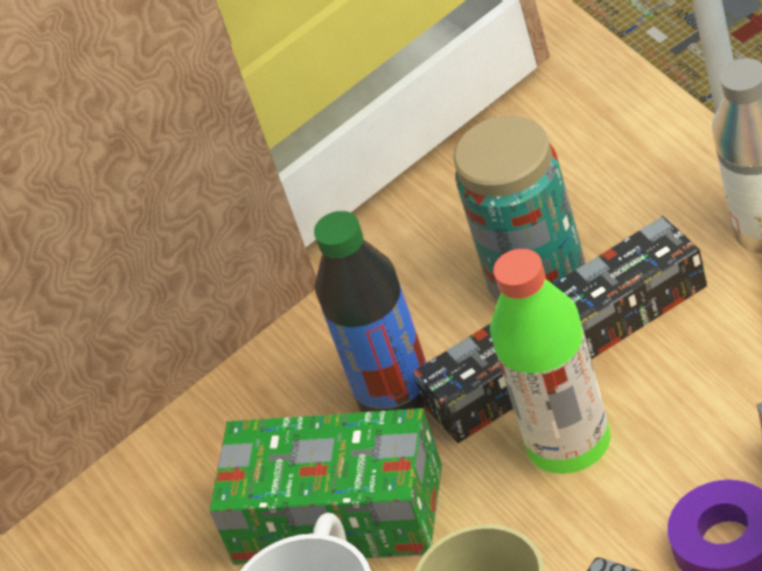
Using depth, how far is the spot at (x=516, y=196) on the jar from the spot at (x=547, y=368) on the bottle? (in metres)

Close to 0.15 m.

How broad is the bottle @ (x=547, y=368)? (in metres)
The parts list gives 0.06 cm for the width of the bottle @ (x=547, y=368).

I think there's been a mix-up: it looks like 0.06 m, not 0.06 cm.

